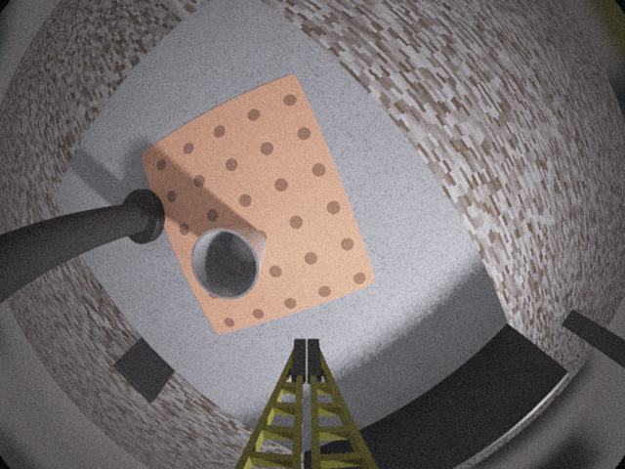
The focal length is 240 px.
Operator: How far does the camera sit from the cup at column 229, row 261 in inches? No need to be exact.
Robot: The cup at column 229, row 261 sits about 12 inches away.
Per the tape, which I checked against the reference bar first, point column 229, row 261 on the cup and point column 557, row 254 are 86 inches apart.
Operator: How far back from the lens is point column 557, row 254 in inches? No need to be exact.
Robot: 45 inches from the camera.
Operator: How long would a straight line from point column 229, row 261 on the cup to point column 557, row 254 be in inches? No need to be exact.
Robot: From what you told me, 86 inches.
